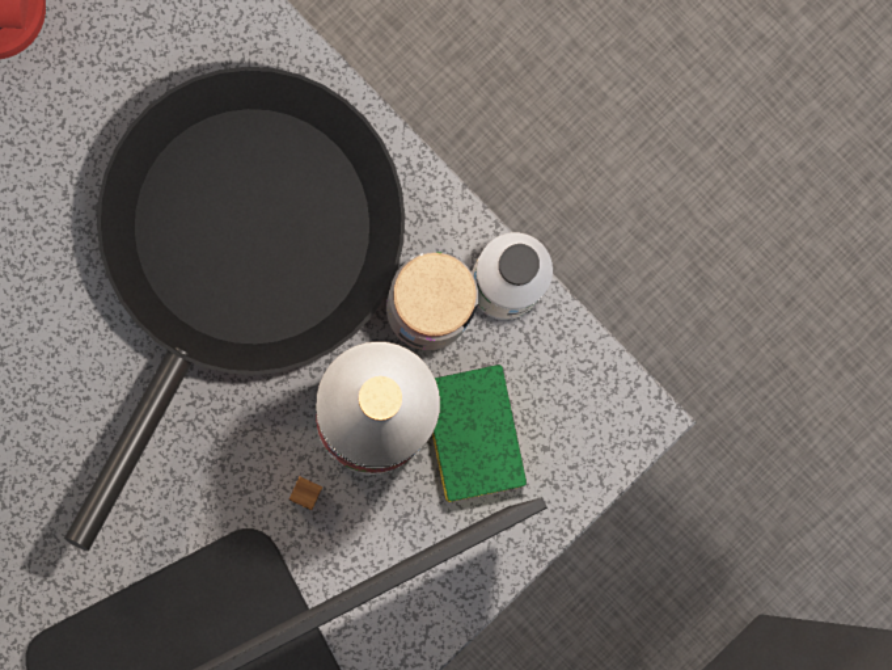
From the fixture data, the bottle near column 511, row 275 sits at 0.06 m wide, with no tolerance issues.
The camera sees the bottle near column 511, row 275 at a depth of 2.37 m.
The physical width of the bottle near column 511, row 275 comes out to 0.06 m.
